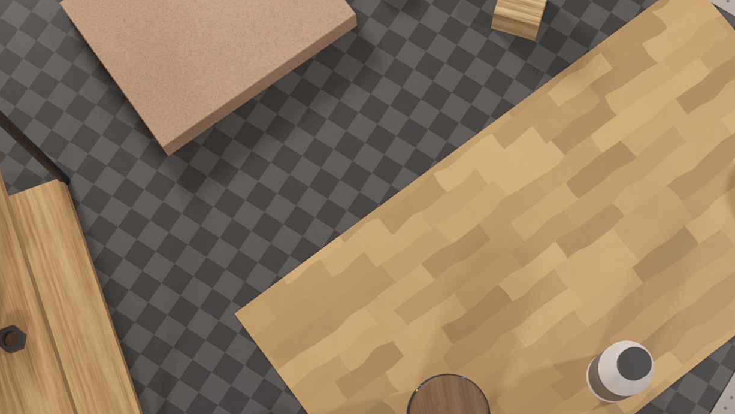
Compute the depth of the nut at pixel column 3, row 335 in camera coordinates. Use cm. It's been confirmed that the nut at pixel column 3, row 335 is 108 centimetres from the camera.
108
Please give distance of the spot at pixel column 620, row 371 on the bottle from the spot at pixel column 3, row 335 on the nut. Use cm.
54.4
